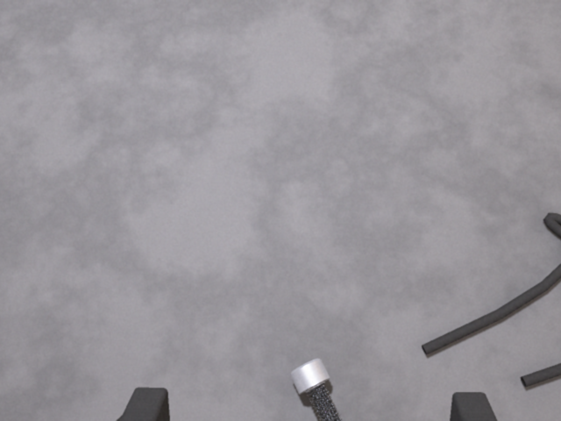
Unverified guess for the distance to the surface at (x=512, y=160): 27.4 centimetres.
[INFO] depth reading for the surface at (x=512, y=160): 29.6 centimetres
